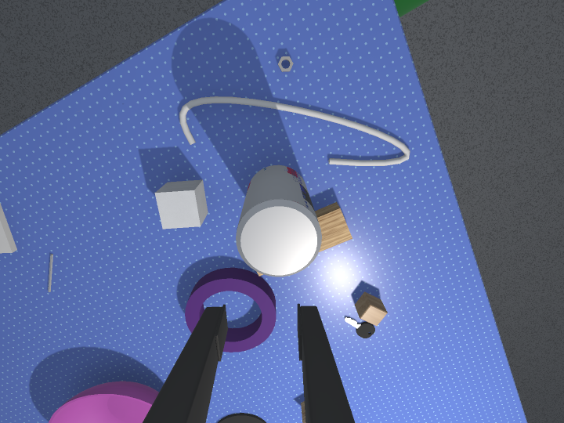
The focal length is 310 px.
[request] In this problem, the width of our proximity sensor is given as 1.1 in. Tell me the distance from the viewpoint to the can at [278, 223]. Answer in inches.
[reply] Estimated at 9.1 in.
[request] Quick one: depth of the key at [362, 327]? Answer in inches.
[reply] The camera is 16.4 in from the key at [362, 327].
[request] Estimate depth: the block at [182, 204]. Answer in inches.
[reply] I'd say 12.2 in.
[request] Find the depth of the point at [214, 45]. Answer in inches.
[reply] I'd say 11.7 in.
